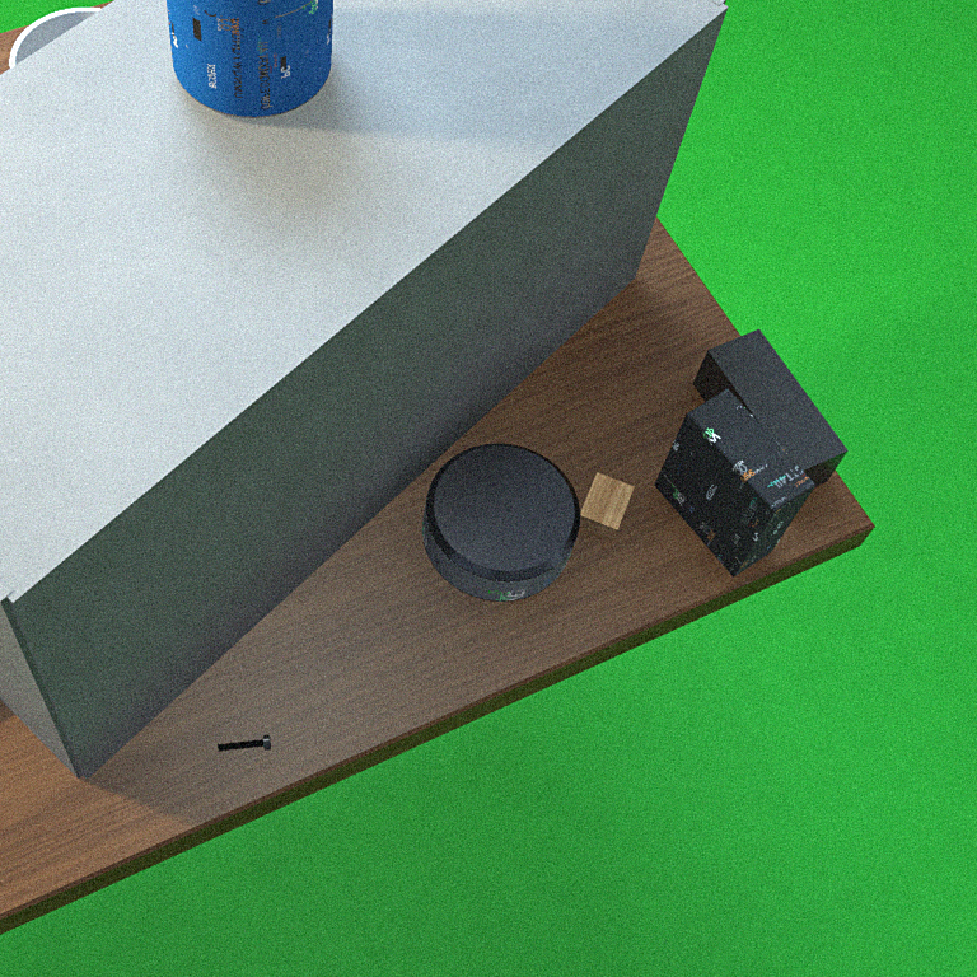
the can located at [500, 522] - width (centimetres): 8.4
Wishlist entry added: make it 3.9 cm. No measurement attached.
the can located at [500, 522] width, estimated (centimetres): 8.4
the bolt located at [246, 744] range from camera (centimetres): 74.3
